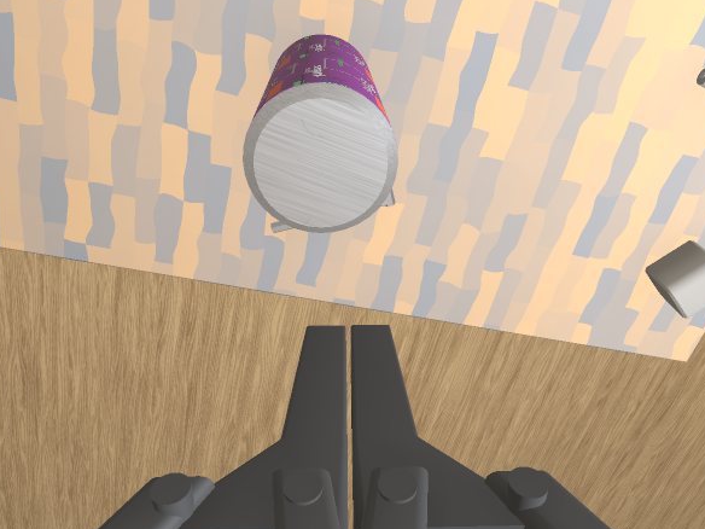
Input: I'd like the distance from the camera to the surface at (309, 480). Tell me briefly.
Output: Around 2.6 in.
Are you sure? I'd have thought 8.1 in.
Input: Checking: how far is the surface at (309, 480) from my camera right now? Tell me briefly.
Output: Close to 2.6 in.
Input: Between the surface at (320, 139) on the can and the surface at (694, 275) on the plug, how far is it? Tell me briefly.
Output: Just about 10.5 in.
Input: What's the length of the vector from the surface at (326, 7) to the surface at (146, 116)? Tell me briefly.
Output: I'd say 4.4 in.
